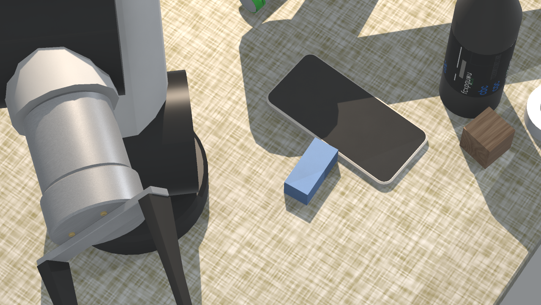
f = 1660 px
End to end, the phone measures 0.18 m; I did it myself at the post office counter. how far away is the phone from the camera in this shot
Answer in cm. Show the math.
Real span ≈ 18.0 cm, as given
Edge pixels: (285, 75), (409, 163)
Apparent span = √((409 - 285)² + (163 - 75)²) = 152 px
Depth = focal length × real span / apparent span = 1660 × 18.0 / 152 = 196.6 cm
